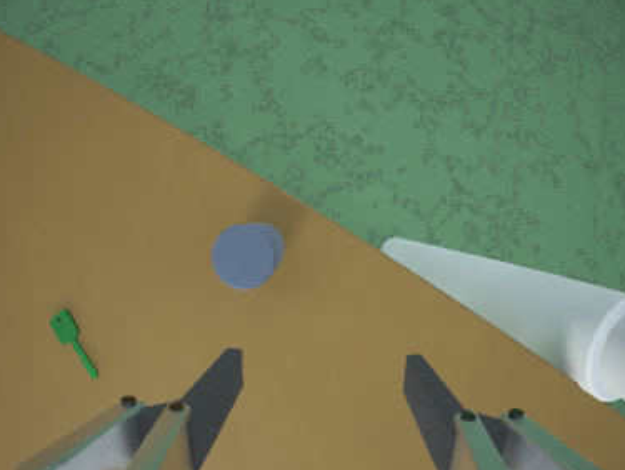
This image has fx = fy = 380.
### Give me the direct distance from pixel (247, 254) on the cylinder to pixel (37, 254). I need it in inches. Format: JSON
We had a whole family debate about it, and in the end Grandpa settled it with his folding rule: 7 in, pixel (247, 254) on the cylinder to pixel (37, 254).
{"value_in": 7}

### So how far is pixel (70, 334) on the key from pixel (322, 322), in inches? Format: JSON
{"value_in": 7}

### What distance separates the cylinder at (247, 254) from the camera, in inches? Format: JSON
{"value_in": 6}

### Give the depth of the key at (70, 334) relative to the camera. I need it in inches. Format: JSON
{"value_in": 9}

